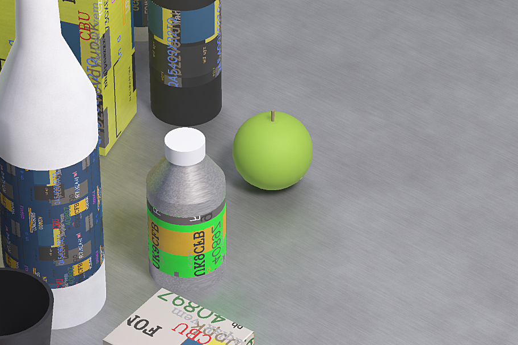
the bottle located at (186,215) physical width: 0.06m
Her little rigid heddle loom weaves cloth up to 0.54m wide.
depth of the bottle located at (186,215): 1.68m
